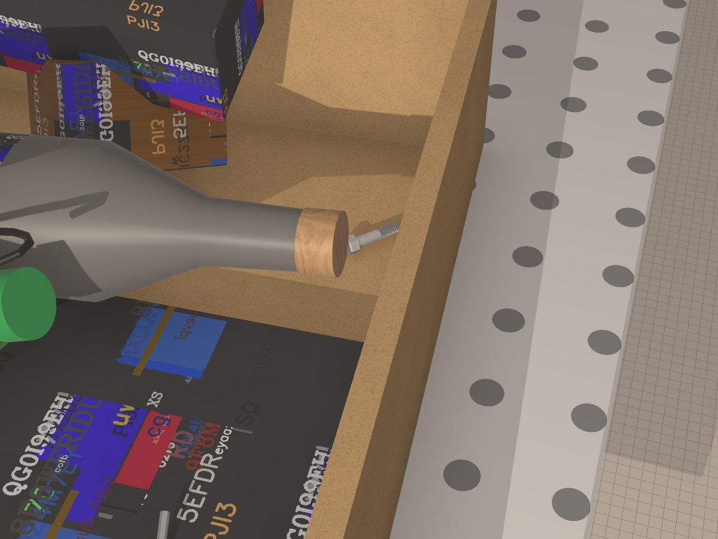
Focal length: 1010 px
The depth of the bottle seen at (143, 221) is 17.5 inches.
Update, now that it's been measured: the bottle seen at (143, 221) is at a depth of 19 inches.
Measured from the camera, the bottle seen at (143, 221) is 19 inches away.
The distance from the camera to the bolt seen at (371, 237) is 23.6 inches.
